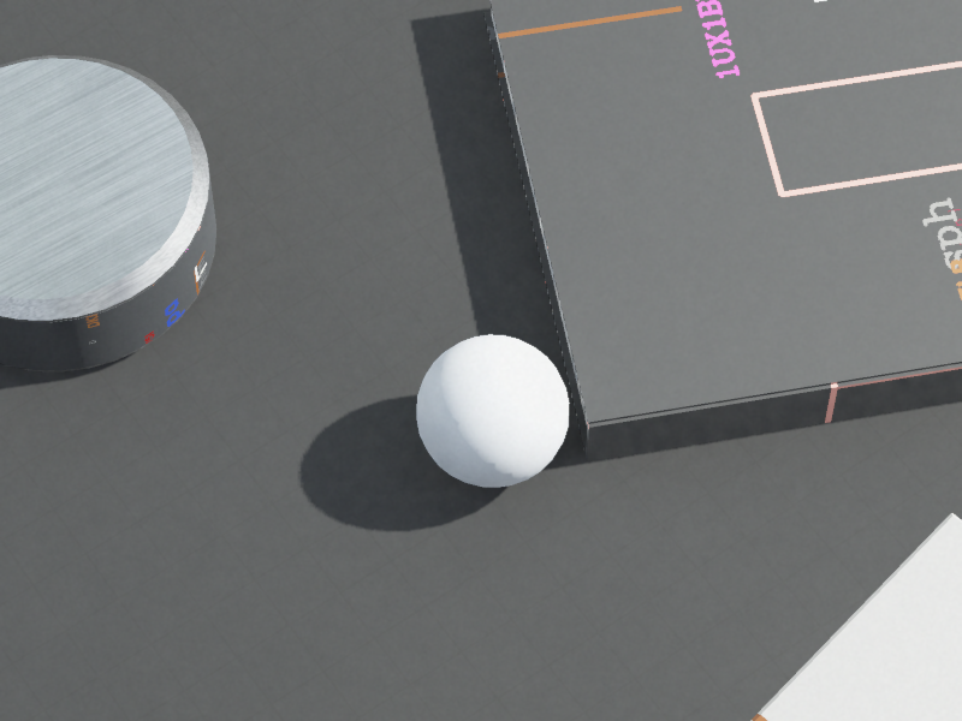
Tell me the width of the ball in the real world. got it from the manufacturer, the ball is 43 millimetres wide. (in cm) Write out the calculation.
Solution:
Real span = 4.3 cm (given)
Answer: 4.3 cm
